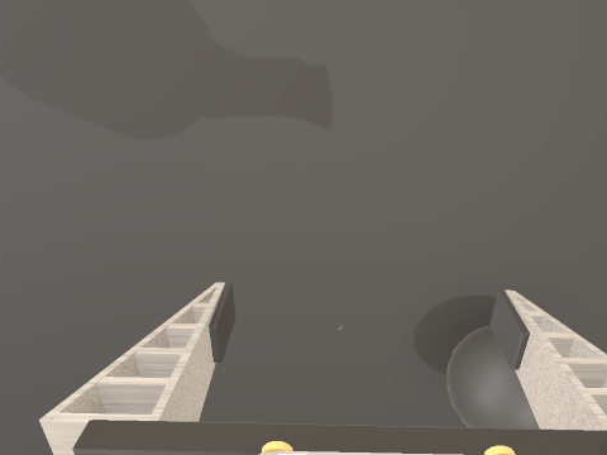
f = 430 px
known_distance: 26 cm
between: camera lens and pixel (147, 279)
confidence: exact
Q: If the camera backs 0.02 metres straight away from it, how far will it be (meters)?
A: 0.28 metres
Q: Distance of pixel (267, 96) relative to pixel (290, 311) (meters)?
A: 0.13 metres
